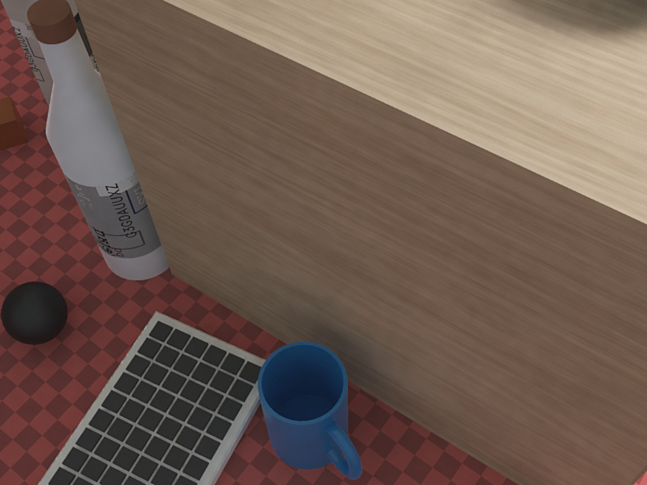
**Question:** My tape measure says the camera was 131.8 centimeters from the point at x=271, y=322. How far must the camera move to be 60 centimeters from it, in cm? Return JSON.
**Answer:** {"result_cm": 71.8}

